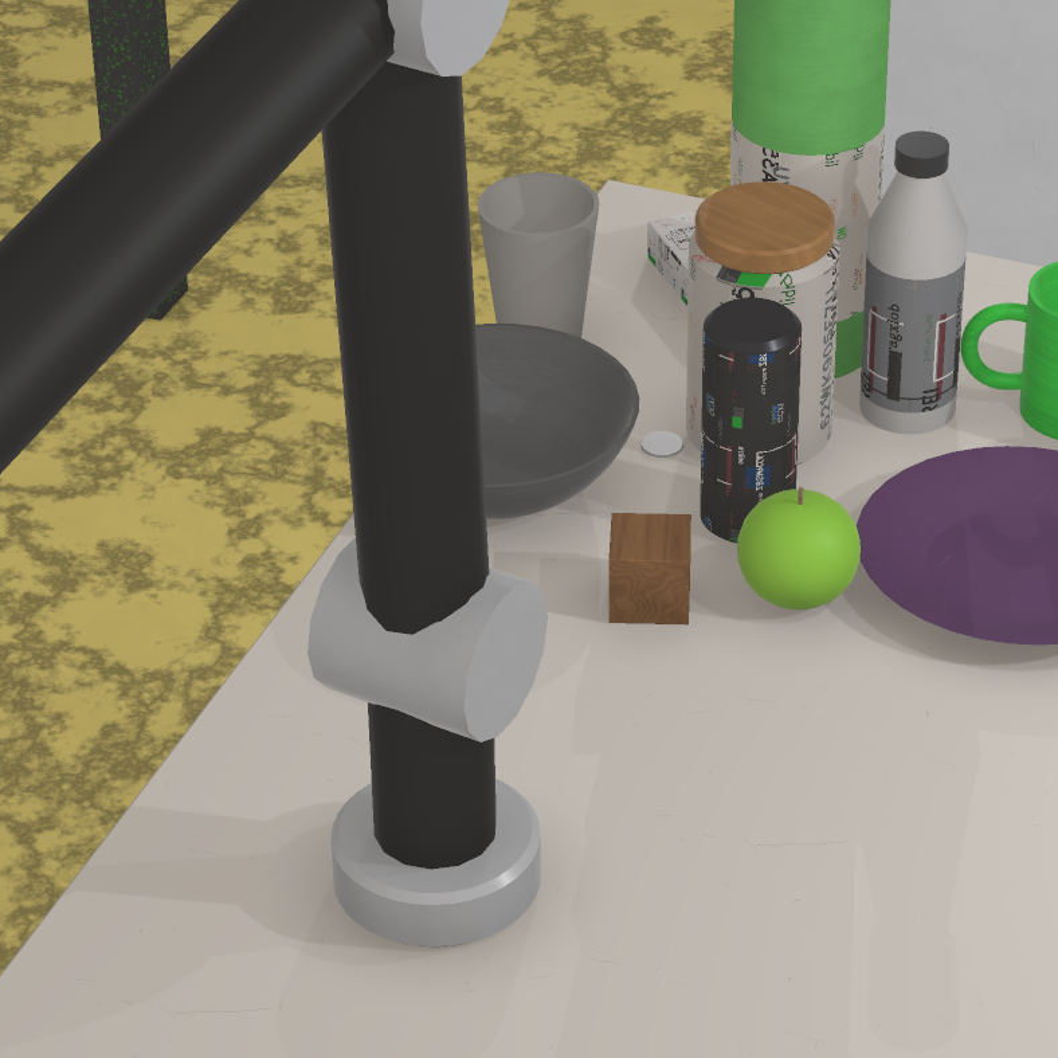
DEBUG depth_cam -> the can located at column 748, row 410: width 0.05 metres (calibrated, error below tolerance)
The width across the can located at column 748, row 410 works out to 0.05 metres.
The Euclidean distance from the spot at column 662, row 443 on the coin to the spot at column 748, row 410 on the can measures 0.14 metres.
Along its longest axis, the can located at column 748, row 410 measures 0.12 metres.
